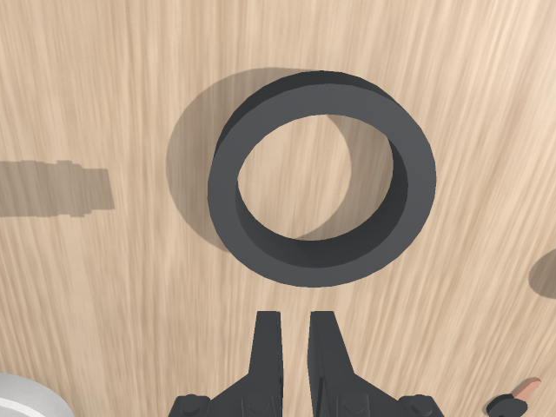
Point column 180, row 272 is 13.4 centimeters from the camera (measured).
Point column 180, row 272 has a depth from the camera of 13.4 centimeters.
